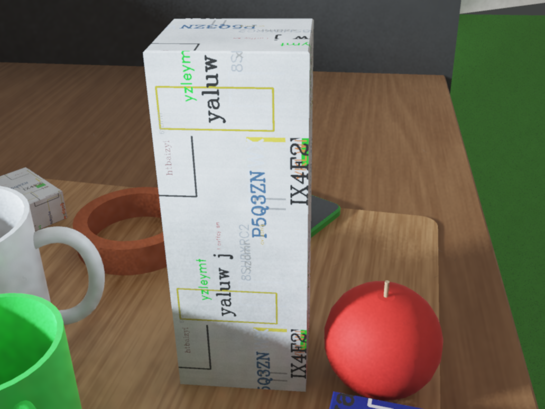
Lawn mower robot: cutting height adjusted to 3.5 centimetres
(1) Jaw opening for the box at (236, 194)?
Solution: 7.9 centimetres
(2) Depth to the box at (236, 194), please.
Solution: 32.3 centimetres
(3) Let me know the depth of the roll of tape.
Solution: 55.7 centimetres
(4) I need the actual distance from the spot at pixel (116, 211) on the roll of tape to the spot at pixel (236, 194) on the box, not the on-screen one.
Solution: 26.2 centimetres
